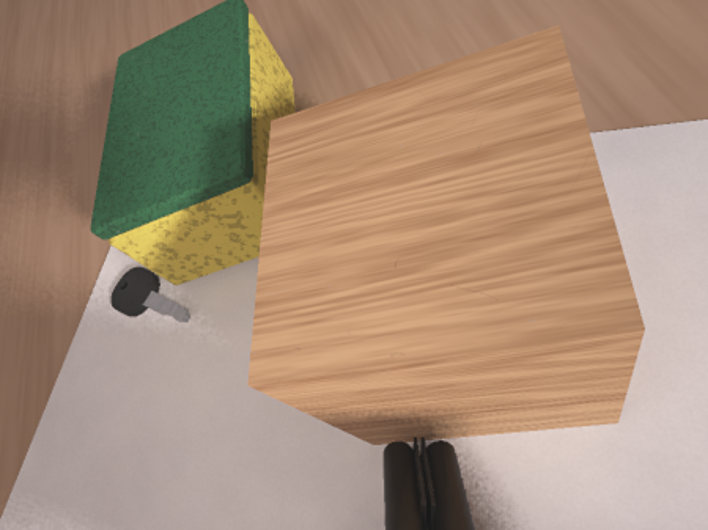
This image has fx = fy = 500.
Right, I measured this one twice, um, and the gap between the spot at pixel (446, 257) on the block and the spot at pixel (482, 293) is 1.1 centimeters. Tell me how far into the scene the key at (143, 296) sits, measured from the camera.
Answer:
23.2 centimeters.
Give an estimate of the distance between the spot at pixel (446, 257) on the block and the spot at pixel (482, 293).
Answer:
1.1 centimeters.
